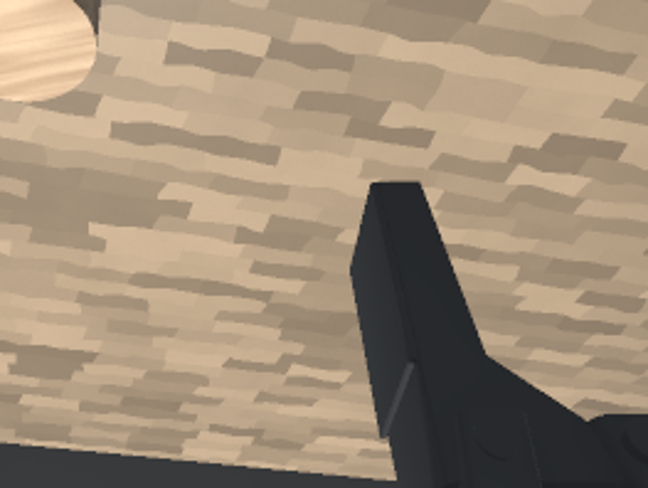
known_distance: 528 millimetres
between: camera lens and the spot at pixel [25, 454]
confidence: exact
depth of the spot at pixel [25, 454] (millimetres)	528
